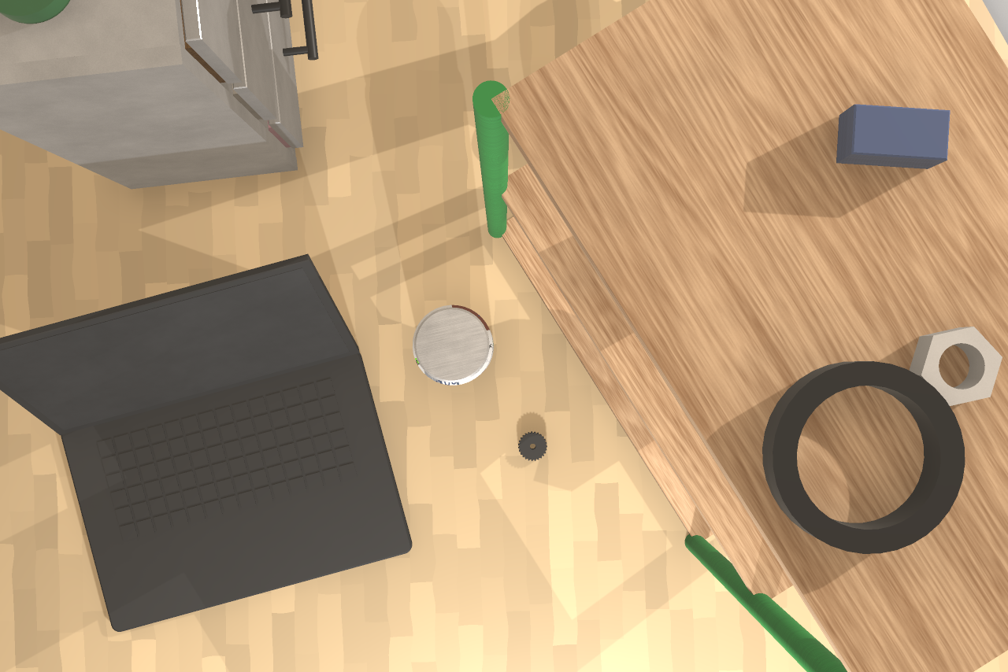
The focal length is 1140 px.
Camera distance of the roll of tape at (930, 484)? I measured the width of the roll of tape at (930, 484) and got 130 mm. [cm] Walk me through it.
True span ≈ 13.0 cm (your figure)
Edge pixels: (762, 457), (964, 457)
Span in pixels = 964 − 762 = 202 px
Depth = focal length × true span / span in pixels = 1140 × 13.0 / 202 = 73.4 cm
